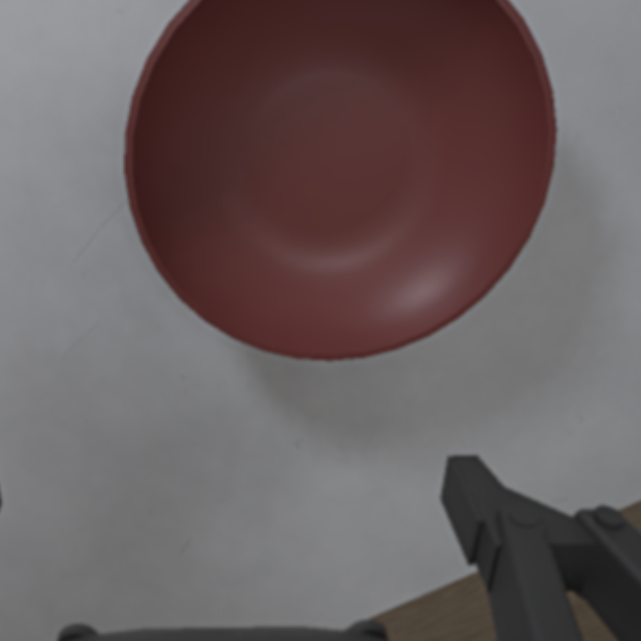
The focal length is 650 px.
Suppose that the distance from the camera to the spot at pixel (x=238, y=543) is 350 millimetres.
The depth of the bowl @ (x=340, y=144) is 265 millimetres.
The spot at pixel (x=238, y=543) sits 350 millimetres from the camera.
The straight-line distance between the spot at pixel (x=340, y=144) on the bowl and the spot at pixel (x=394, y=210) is 38 millimetres.
